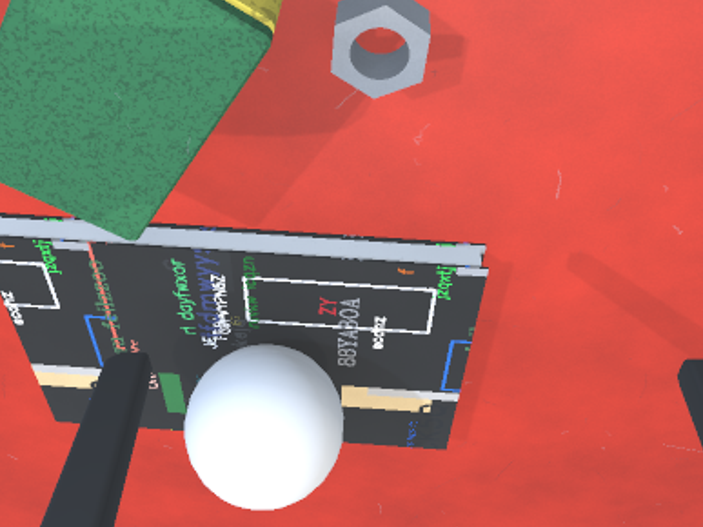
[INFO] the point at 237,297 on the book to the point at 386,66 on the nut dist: 11 centimeters
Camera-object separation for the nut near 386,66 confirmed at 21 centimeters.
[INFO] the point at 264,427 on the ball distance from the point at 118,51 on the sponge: 14 centimeters
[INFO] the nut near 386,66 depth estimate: 21 centimeters
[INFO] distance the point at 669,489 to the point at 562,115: 25 centimeters
